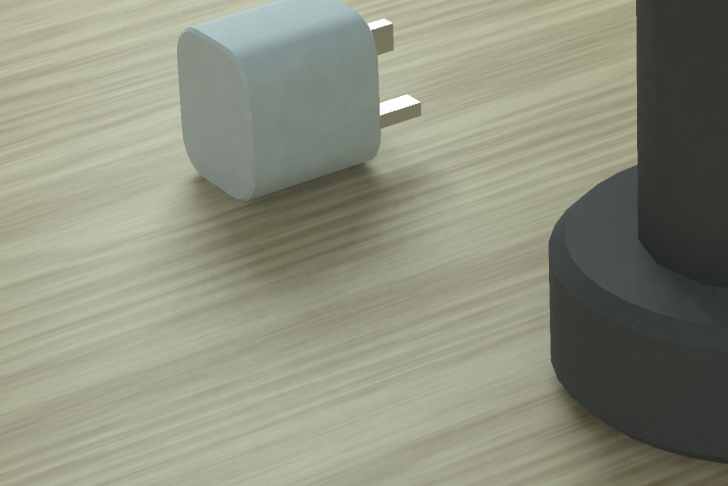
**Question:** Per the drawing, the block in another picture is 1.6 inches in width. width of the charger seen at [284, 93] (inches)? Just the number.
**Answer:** 2.2

